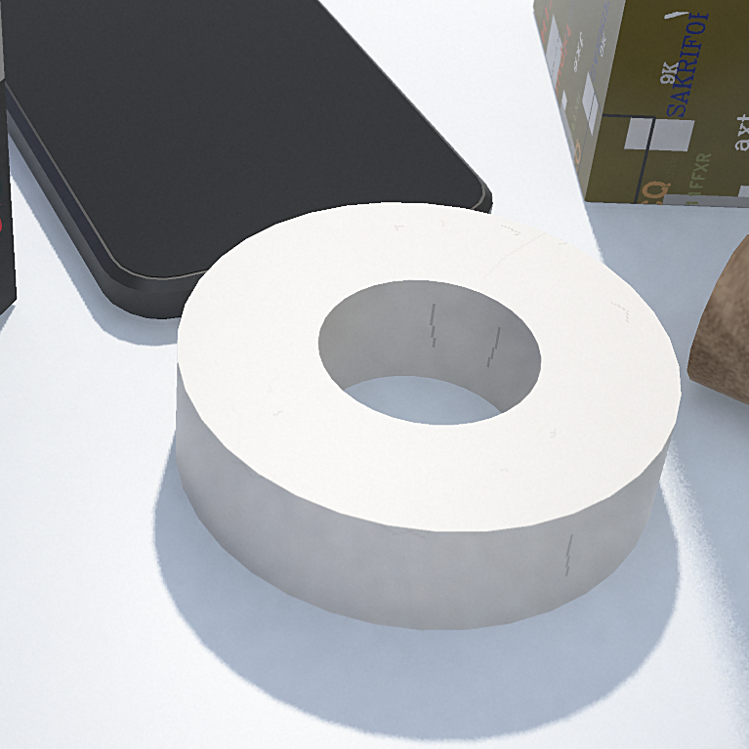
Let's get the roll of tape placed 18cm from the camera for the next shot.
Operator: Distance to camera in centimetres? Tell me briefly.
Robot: Roughly 22.4cm from the viewpoint.
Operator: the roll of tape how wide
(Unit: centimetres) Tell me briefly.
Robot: I'd estimate 6.8cm.
